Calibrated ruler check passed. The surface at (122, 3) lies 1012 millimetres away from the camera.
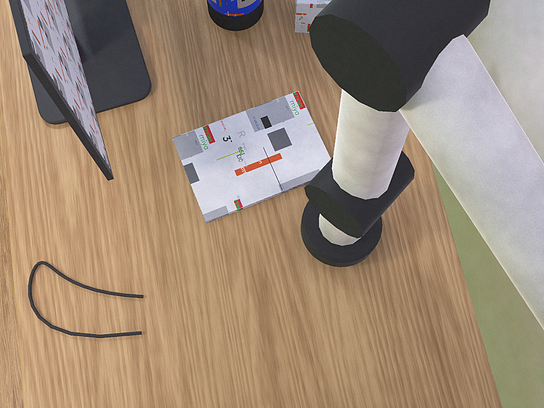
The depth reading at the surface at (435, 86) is 428 millimetres.
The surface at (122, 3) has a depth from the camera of 1012 millimetres.
